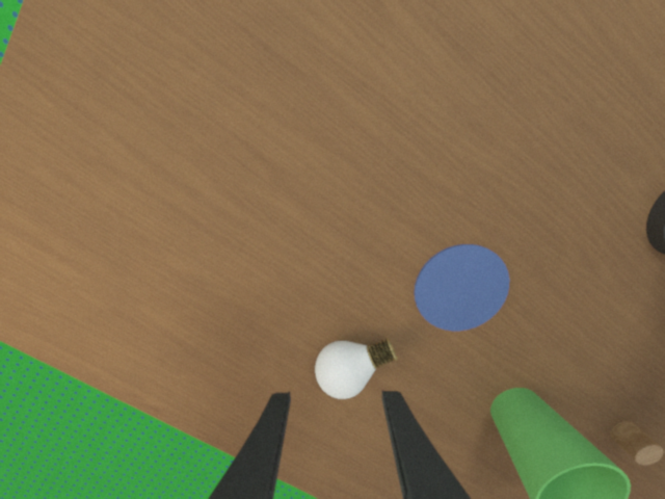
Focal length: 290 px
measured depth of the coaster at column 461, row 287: 32 cm
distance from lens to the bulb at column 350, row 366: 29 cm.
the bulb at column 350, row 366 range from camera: 29 cm
